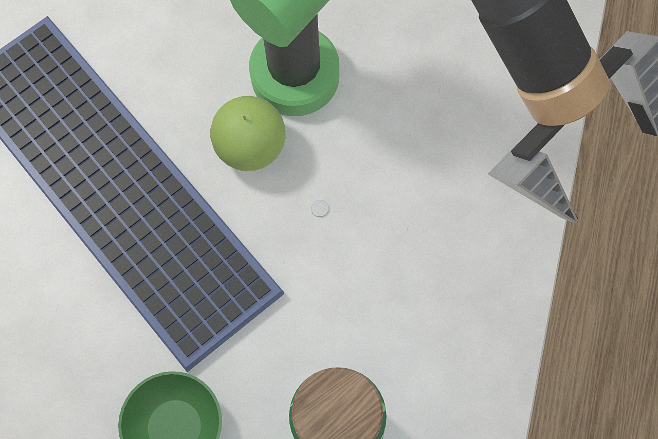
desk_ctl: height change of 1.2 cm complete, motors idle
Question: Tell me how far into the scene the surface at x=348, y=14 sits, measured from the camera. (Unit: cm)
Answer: roughly 124.3 cm

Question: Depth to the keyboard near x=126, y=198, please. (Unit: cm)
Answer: roughly 115.7 cm

